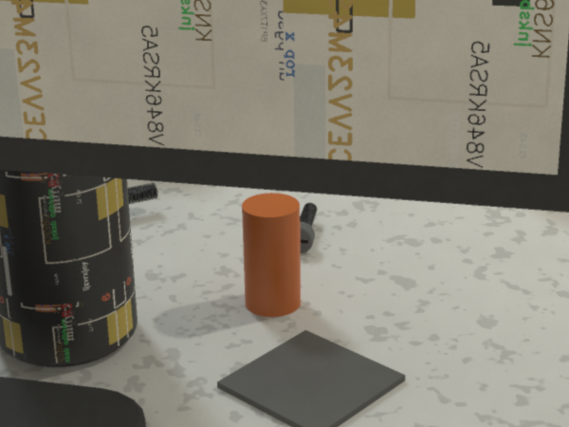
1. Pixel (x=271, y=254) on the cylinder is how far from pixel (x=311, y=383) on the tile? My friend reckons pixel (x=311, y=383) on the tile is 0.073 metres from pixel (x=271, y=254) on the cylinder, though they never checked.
Approximately 0.072 metres.
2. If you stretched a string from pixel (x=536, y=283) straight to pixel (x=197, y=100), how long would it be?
Approximately 0.309 metres.
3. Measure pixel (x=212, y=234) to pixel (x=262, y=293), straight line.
Approximately 0.094 metres.
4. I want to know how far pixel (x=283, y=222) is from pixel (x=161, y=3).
Approximately 0.235 metres.
